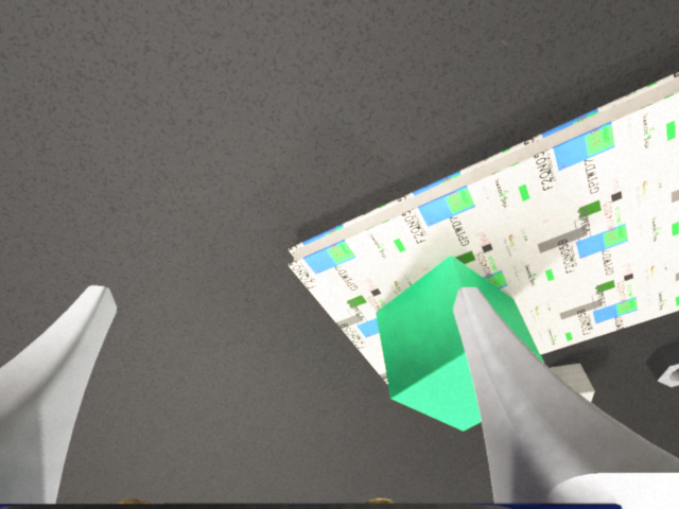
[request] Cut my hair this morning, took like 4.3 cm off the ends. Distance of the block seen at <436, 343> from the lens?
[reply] 19.9 cm
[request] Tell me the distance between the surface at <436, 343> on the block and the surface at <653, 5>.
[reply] 14.1 cm
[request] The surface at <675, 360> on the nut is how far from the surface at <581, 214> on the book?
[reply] 14.9 cm
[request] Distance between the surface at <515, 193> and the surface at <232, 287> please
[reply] 13.8 cm
